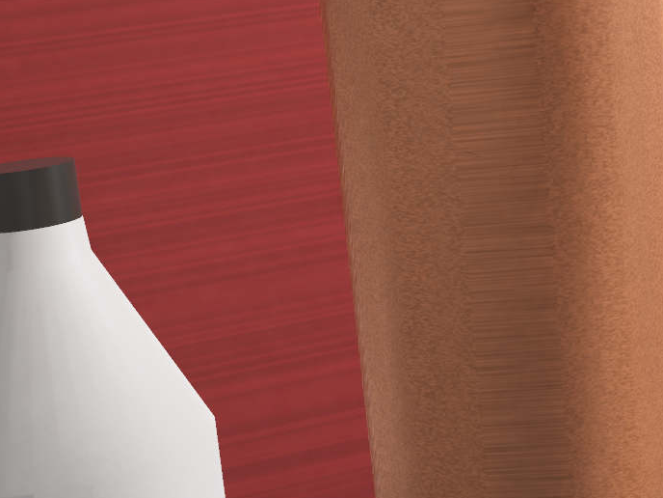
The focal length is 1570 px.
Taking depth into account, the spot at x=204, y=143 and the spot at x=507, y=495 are 8.2 inches apart.
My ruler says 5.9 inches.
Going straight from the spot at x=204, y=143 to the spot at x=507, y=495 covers 5.9 inches.
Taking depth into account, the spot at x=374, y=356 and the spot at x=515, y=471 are 1.1 inches apart.
